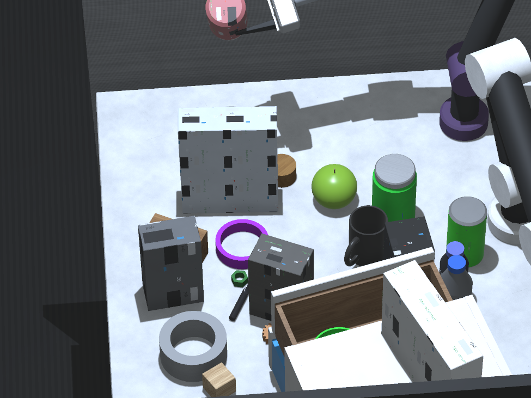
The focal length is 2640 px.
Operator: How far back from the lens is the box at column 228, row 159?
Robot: 455 centimeters
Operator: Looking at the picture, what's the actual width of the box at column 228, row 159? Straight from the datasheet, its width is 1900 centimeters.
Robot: That 1900 centimeters doesn't fit this picture. I'd estimate 17 centimeters.
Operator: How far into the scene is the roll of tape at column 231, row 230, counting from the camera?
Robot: 463 centimeters
